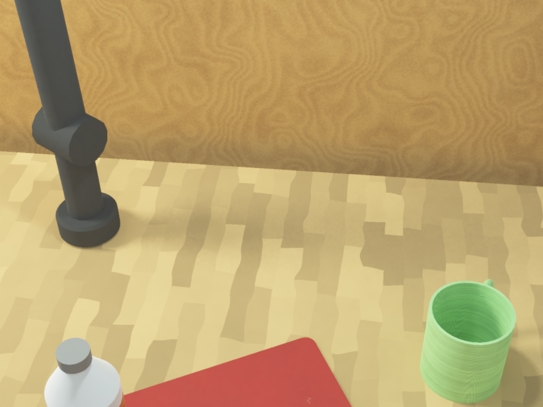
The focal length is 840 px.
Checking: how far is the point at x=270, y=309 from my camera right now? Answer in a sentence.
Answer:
Its depth is about 39.2 inches.
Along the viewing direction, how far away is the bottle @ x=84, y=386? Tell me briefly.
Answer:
Estimated at 29.1 inches.
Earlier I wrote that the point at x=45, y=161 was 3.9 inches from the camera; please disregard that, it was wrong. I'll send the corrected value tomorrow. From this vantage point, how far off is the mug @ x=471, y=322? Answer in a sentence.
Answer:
The camera is 36.6 inches from the mug @ x=471, y=322.
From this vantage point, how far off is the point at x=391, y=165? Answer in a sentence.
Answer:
I'd say 48 inches.
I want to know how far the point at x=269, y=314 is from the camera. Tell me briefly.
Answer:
Depth: 39 inches.
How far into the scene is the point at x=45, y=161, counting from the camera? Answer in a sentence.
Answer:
The point at x=45, y=161 sits about 48.1 inches away.
